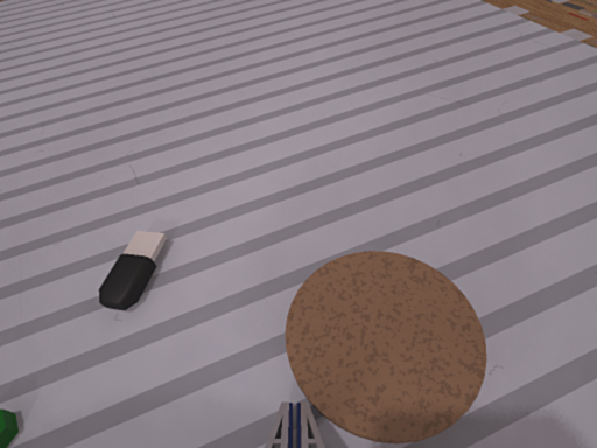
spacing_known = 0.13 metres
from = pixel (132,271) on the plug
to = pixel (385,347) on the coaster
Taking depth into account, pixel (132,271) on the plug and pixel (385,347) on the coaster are 0.13 metres apart.
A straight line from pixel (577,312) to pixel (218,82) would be 0.31 metres long.
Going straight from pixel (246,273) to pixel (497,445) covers 0.13 metres.
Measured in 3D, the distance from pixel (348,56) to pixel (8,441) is 0.36 metres.
